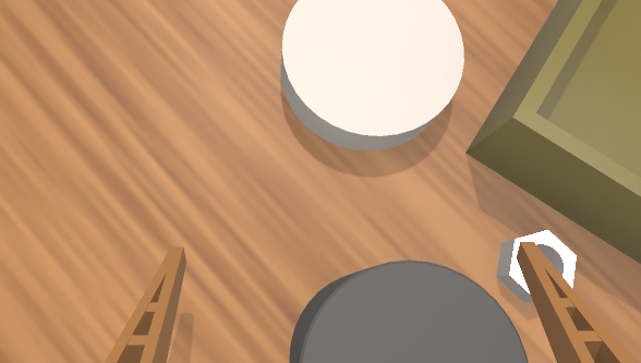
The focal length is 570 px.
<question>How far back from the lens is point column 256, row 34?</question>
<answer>19.6 cm</answer>
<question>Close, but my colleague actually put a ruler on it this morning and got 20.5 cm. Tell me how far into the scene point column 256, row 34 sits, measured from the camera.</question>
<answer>20.5 cm</answer>
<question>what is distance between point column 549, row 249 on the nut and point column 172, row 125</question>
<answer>13.2 cm</answer>
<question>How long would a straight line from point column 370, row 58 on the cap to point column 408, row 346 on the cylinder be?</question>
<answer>9.4 cm</answer>
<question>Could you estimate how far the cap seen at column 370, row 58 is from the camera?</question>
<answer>18.7 cm</answer>
